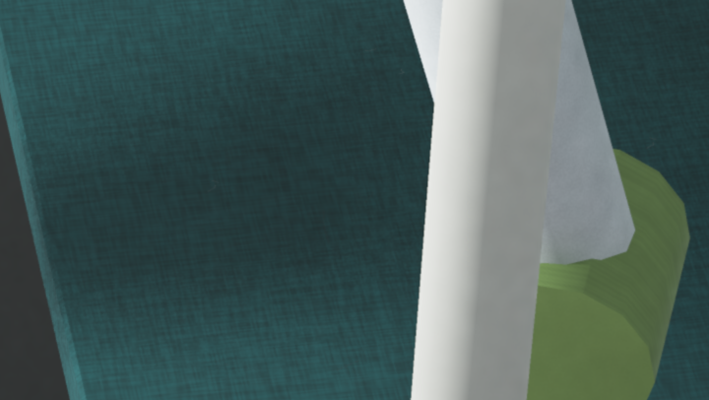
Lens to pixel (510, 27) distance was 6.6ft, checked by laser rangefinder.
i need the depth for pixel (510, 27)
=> 6.6ft.
